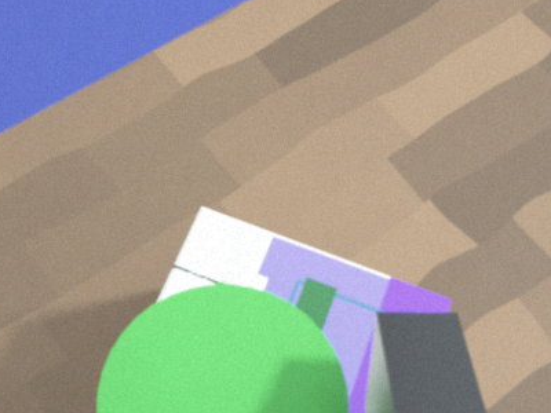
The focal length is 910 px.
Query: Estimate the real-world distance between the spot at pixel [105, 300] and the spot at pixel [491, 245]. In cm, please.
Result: I get 10.8cm.
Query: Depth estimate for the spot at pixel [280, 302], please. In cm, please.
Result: It's 16cm away.
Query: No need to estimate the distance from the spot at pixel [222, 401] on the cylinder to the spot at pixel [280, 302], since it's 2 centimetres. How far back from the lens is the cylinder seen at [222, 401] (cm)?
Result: It's 15.1cm away.
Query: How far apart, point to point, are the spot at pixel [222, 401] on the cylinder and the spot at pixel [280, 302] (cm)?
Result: The answer is 2cm.
